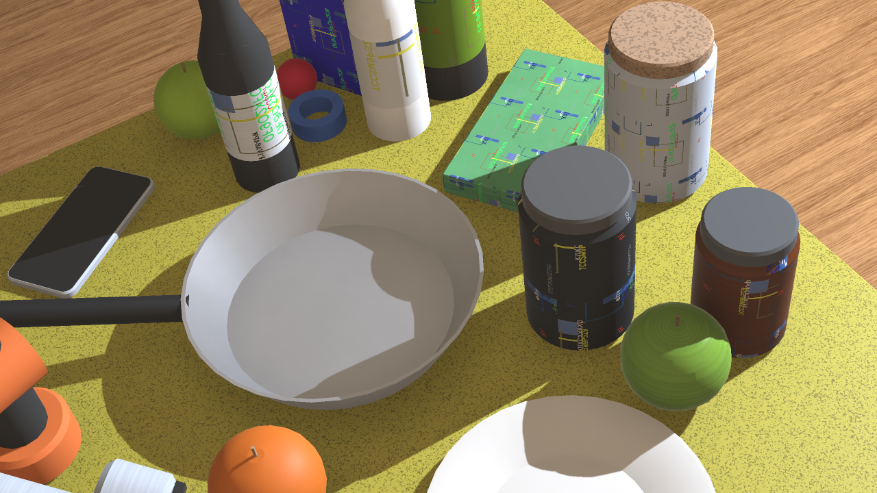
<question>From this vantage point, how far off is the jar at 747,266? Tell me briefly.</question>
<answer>Maybe 84.1 centimeters.</answer>
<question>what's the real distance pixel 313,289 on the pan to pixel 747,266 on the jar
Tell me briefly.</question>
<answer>35.7 centimeters or so.</answer>
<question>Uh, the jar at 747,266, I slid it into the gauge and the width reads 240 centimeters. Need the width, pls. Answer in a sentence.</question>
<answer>I think there's been a mix-up: it looks like 7 centimeters, not 240 centimeters.</answer>
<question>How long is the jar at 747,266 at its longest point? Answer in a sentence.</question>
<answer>I make the jar at 747,266 about 11.9 centimeters.</answer>
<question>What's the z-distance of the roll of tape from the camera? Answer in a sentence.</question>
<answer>I'd say 111.9 centimeters.</answer>
